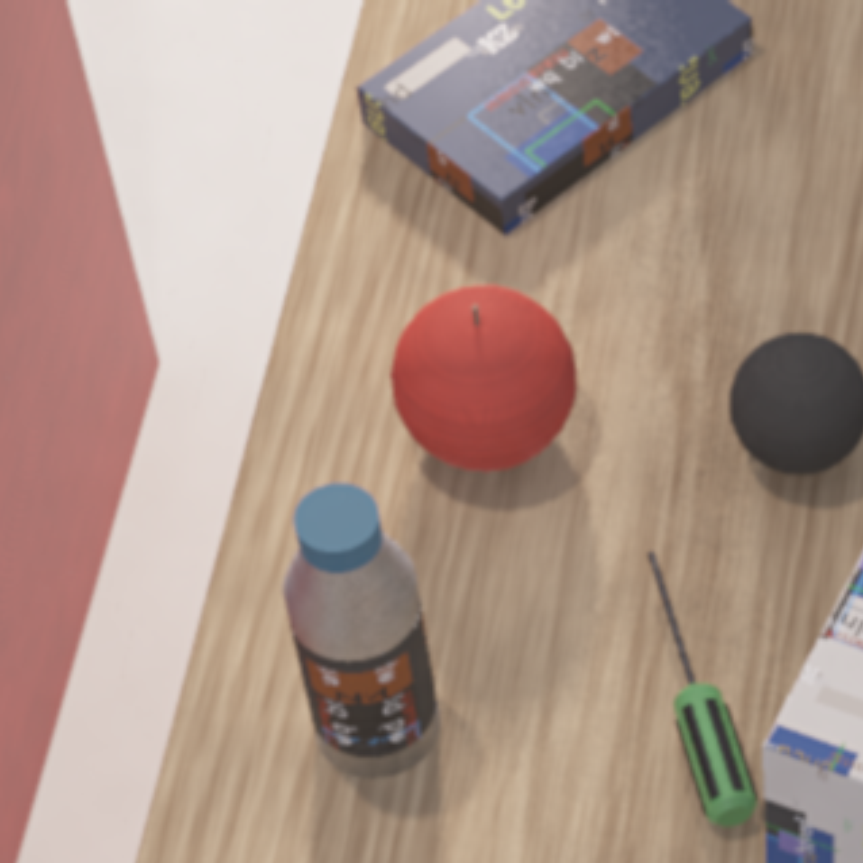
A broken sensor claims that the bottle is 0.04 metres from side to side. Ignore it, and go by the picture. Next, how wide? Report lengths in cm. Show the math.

Depth ≈ 122.8 cm
Opposite edges: (295, 643), (423, 617)
Apparent span = √((423 − 295)² + (643 − 617)²) = 131 px
Focal length ≈ 3410 px
Real span = depth × apparent span / focal length = 122.8 × 131 / 3410 = 4.7 cm
